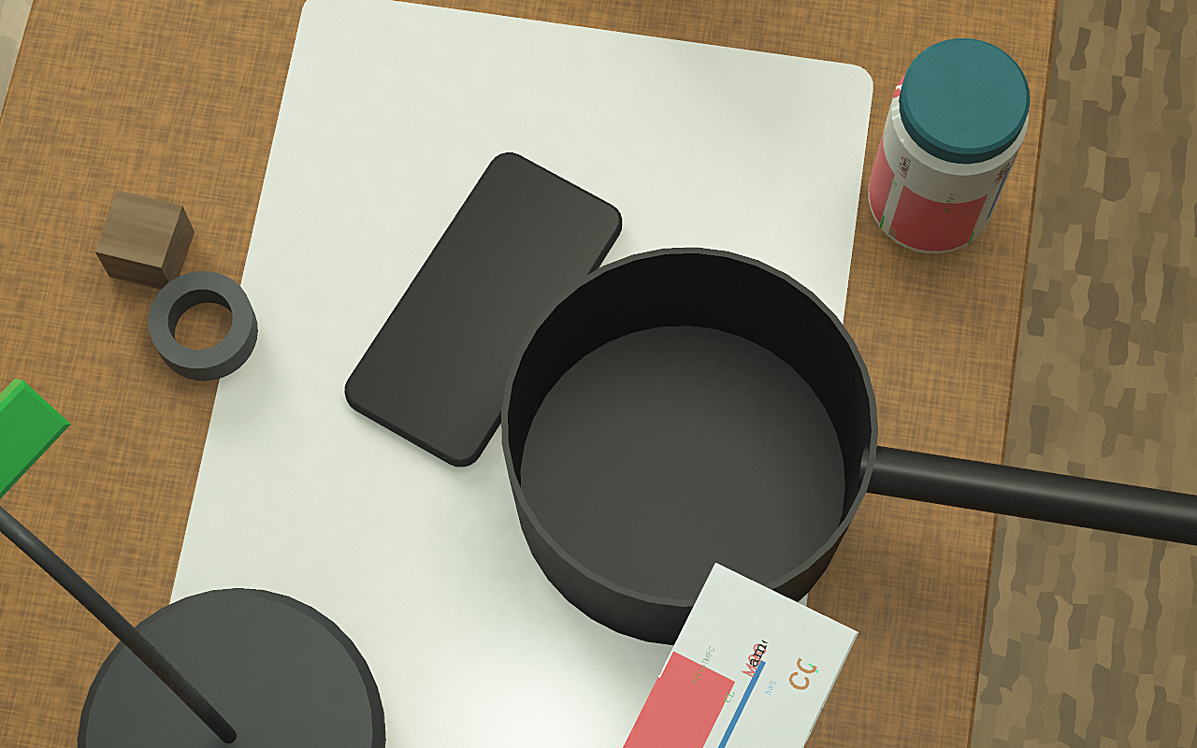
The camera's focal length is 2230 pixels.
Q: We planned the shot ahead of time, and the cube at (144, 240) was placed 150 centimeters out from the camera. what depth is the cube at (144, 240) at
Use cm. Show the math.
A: Distance from the camera ≈ 150.0 cm (given)
There's nothing to calculate: the depth is 150.0 cm.
